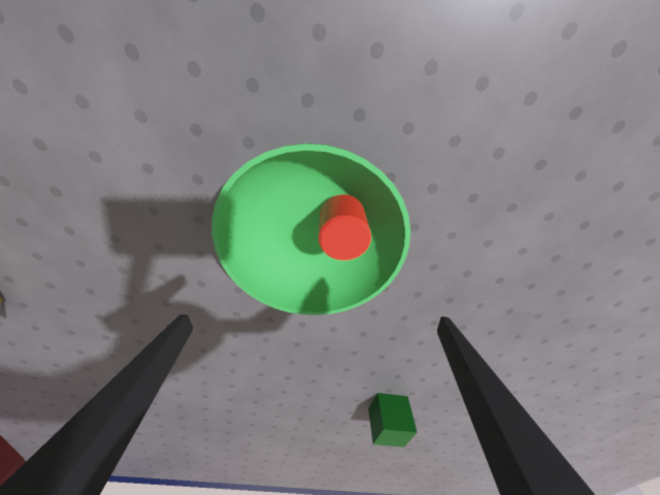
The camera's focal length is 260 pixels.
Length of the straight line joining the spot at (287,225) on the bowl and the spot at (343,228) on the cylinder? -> 2 inches.
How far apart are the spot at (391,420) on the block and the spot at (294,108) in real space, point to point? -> 13 inches.
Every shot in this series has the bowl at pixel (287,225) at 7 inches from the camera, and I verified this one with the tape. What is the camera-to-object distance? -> 7 inches.
